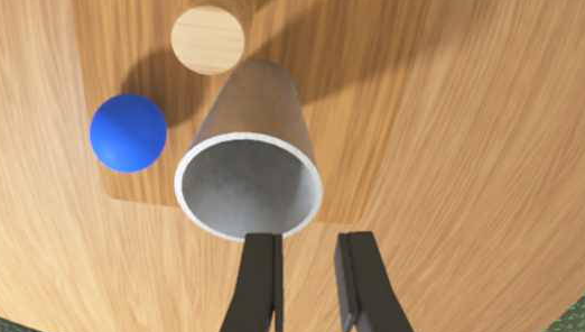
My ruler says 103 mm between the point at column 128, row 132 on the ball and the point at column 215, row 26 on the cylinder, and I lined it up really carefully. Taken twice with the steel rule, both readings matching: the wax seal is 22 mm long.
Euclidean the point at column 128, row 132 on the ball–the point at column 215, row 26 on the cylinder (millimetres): 103
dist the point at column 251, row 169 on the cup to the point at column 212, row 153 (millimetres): 28
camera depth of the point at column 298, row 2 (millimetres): 213
